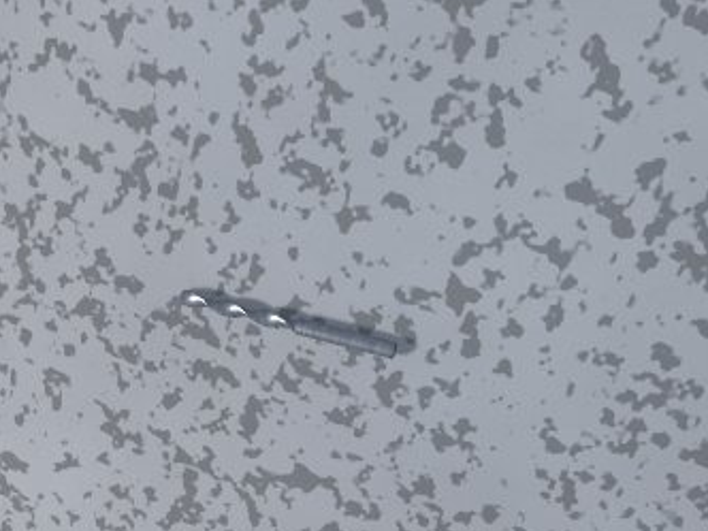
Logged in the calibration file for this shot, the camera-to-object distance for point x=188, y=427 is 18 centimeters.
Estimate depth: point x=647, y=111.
14.1 centimeters
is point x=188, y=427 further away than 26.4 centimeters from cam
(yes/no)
No
